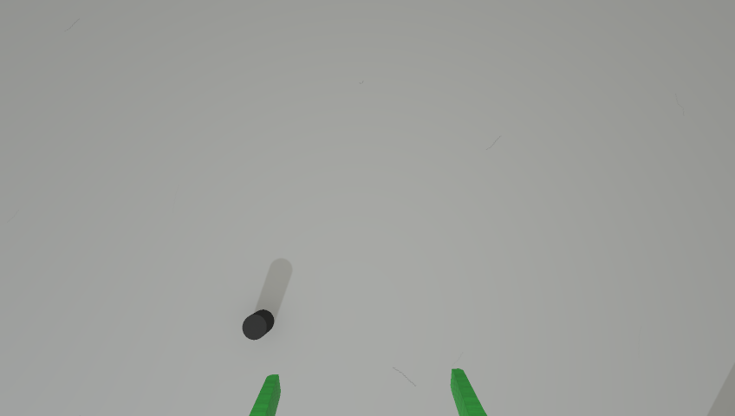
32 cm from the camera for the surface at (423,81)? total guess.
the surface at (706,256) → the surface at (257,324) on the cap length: 30.9 cm
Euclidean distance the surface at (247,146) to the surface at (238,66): 6.4 cm
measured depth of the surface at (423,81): 24.1 cm
